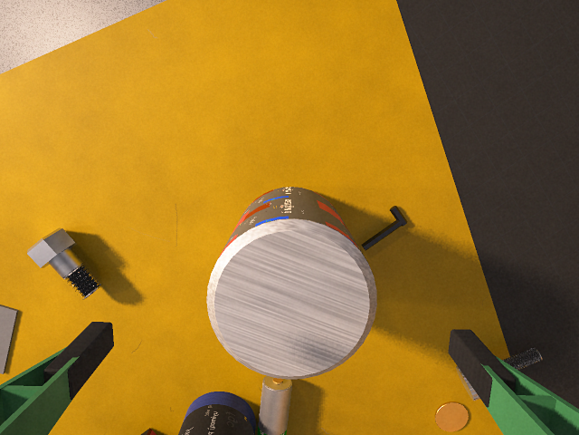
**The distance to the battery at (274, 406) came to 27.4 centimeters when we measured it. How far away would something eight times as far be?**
219.2 centimeters

